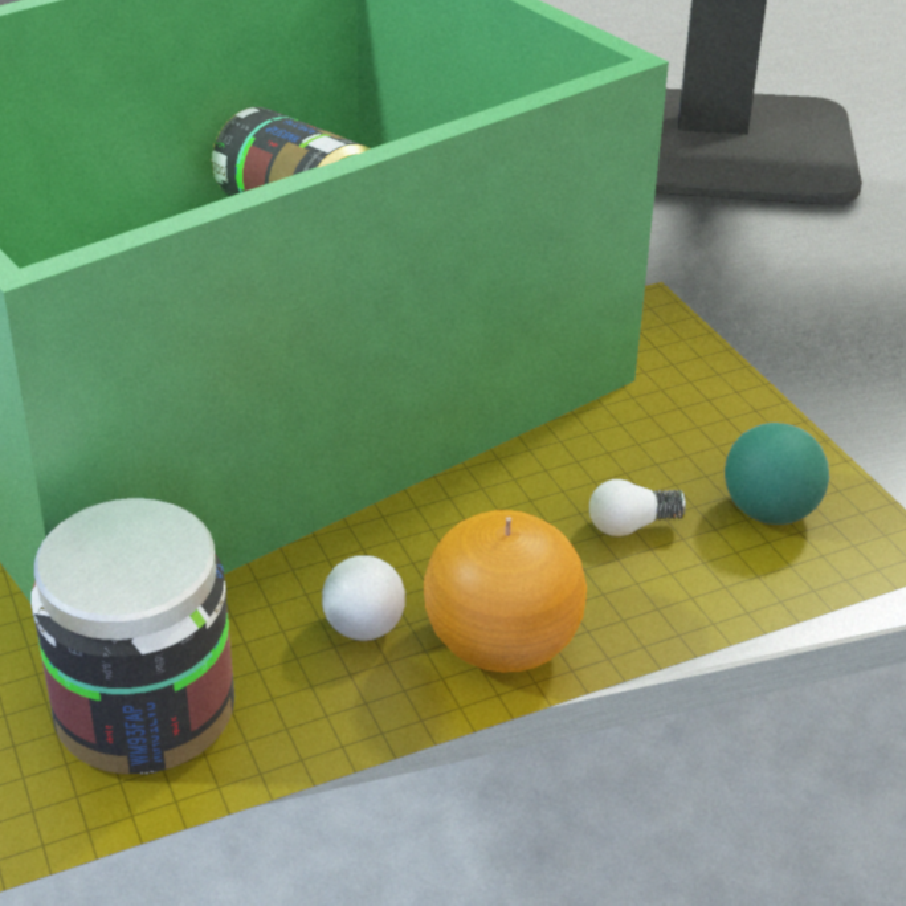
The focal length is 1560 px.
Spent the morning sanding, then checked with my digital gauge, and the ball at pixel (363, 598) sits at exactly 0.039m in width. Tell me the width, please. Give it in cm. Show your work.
True size = 3.9 cm (from the question)
So the width is 3.9 cm.
